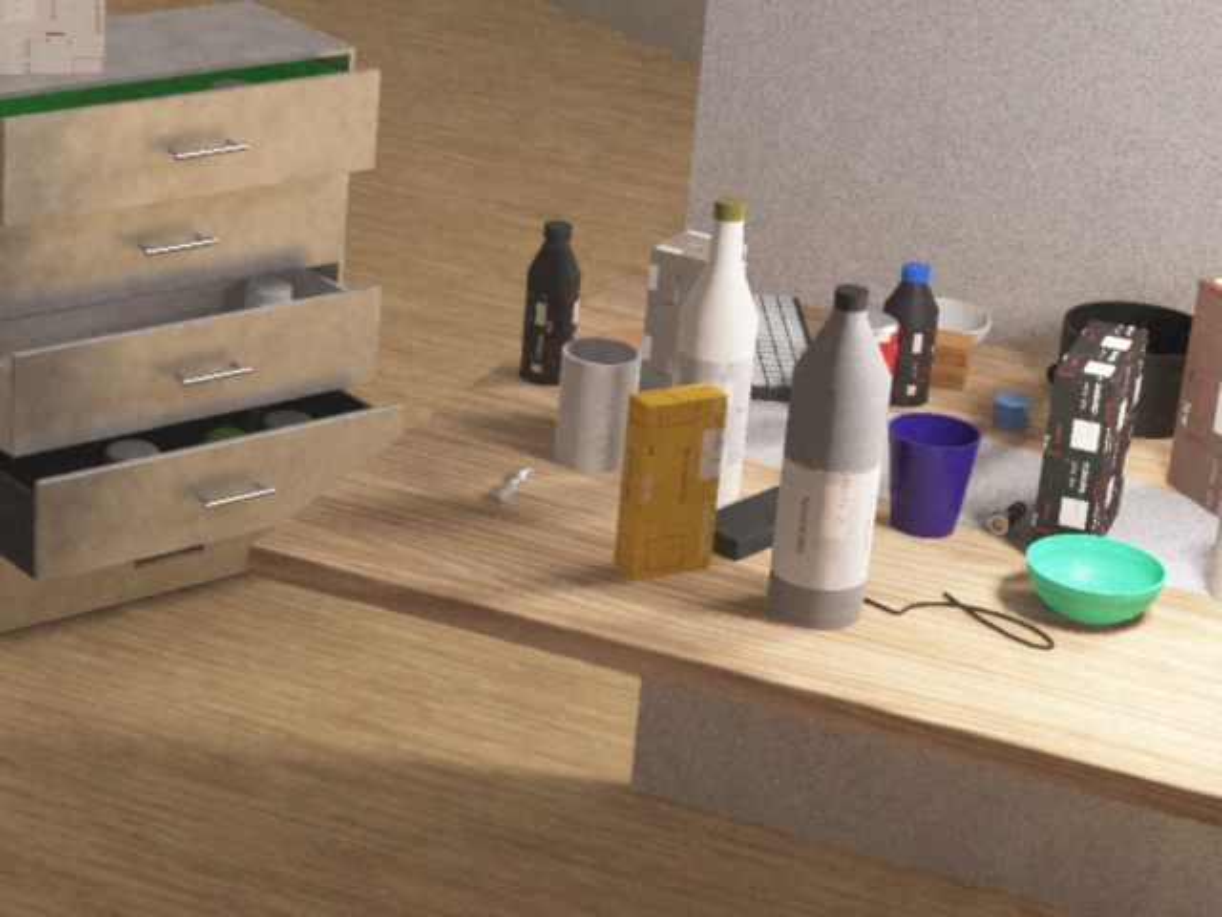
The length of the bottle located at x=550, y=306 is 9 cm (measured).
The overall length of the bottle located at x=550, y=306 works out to 9 cm.
